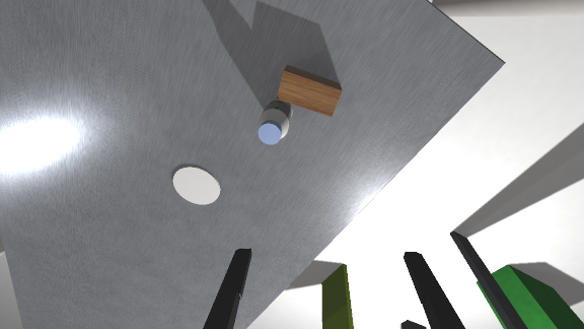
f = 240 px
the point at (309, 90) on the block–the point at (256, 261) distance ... 456mm
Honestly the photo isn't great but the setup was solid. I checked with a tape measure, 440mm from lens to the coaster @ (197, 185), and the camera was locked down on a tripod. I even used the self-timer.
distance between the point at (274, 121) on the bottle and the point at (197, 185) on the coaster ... 234mm
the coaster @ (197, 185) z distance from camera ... 440mm
